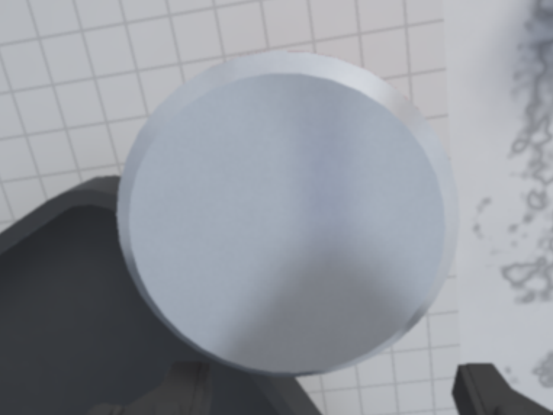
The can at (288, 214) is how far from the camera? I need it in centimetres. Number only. 10.1
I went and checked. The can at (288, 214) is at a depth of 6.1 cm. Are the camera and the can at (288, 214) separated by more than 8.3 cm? No
